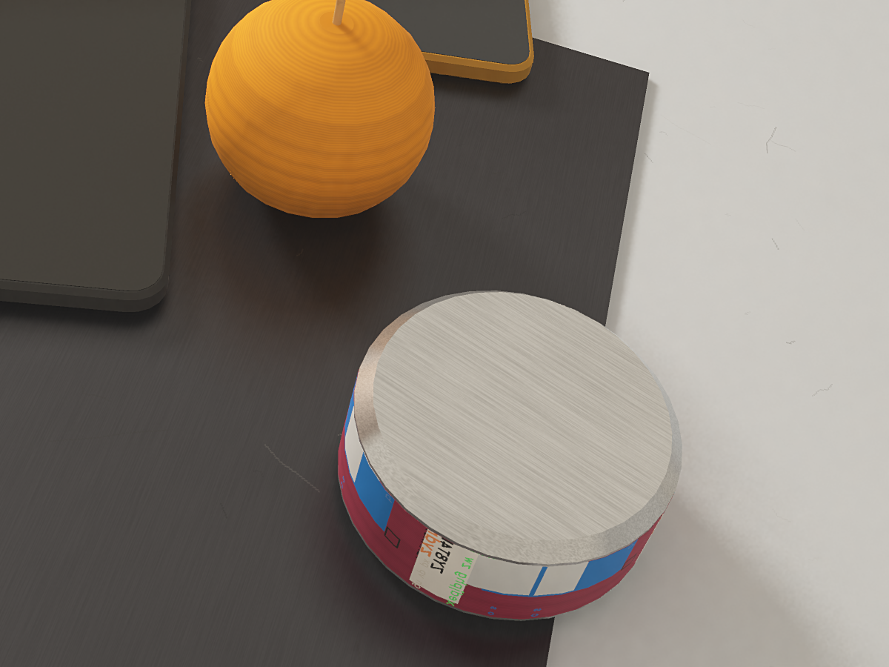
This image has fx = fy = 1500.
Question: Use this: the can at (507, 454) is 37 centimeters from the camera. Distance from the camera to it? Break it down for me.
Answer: Depth ≈ 37.0 cm, as given
There's nothing to calculate: the depth is 37.0 cm.
